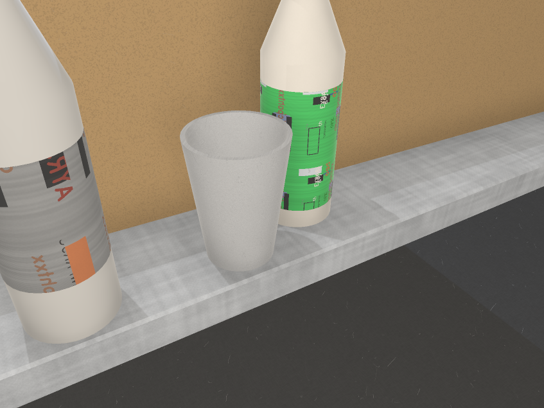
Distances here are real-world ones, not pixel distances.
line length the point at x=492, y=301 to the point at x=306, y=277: 124 centimetres
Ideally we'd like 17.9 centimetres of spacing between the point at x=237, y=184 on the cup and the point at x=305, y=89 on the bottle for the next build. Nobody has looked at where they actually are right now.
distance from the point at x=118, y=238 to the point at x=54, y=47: 13.9 centimetres
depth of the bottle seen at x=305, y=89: 30.2 centimetres
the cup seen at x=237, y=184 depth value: 27.2 centimetres
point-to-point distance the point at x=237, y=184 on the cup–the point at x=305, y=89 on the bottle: 7.9 centimetres
